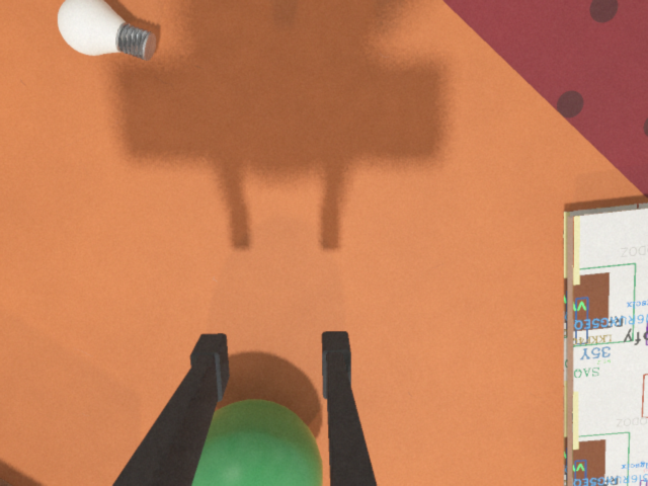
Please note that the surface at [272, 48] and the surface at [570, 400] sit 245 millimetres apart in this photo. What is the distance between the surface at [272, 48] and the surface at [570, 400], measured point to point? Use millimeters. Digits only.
245

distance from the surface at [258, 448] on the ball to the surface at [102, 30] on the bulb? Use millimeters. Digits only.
200

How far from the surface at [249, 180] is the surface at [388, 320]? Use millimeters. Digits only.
106

